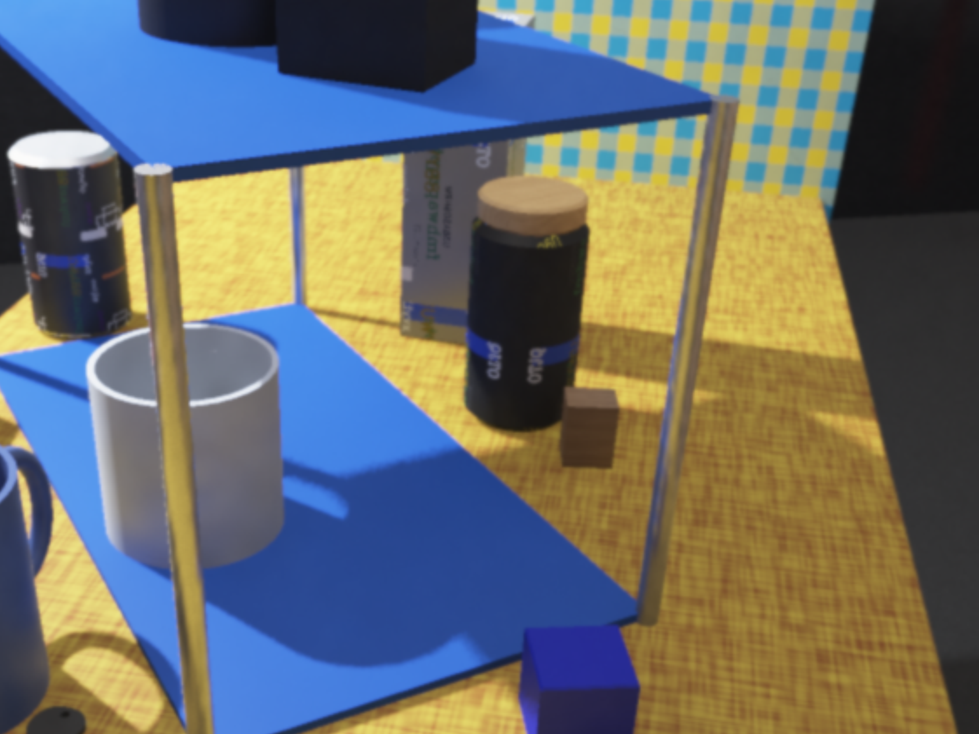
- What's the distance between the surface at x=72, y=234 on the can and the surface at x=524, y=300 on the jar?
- ~30.1 centimeters
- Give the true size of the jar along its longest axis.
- ~14.5 centimeters
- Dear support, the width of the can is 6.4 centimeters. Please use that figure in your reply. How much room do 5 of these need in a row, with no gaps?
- 32 centimeters
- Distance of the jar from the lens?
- ~70.1 centimeters
